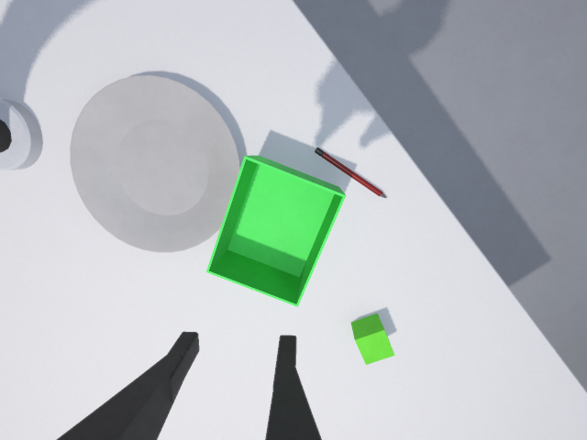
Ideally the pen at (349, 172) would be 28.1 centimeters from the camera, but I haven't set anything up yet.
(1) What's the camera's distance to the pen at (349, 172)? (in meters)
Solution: 0.358 m
